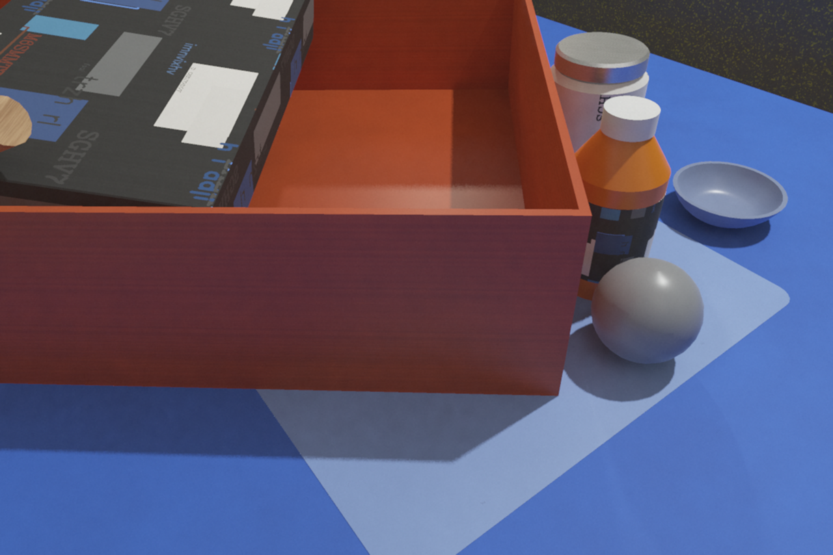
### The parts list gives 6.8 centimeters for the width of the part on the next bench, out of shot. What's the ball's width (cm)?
5.7 centimeters

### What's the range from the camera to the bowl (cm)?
48.4 centimeters

